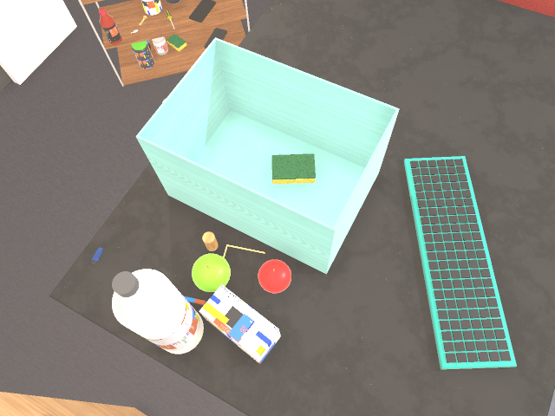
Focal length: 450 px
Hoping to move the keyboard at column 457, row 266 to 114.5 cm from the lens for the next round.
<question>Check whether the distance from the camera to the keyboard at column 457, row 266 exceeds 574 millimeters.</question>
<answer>yes</answer>
